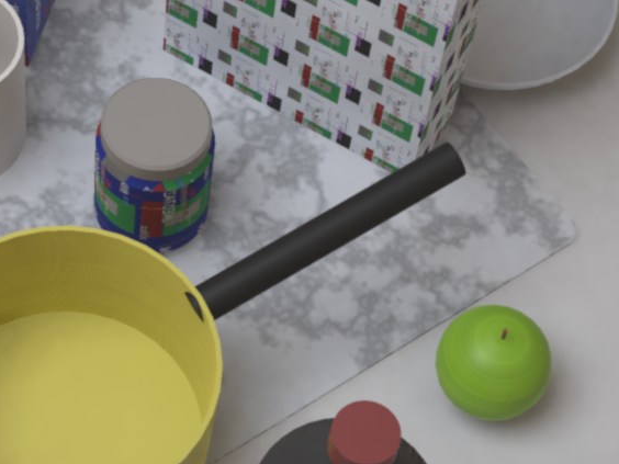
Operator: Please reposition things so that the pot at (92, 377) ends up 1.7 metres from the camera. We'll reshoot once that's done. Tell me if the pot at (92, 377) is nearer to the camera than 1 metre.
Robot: No.
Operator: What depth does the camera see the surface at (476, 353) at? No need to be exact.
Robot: 1.2 metres.
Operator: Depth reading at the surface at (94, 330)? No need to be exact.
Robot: 1.3 metres.
